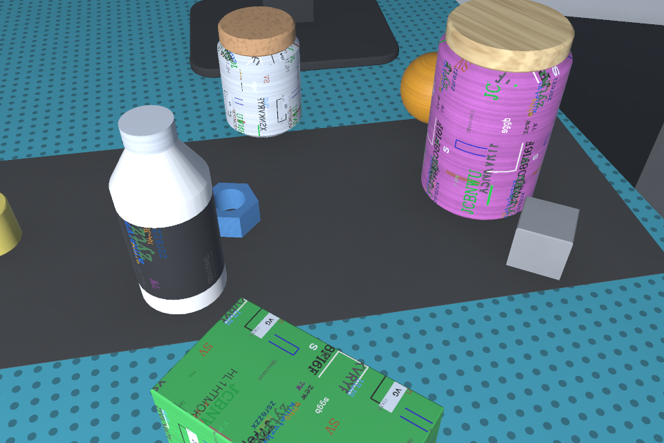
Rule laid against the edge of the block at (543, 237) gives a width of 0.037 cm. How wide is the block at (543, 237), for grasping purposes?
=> That 0.037 cm doesn't fit this picture. I'd estimate 0.037 m.
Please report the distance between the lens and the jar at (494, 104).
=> 0.405 m
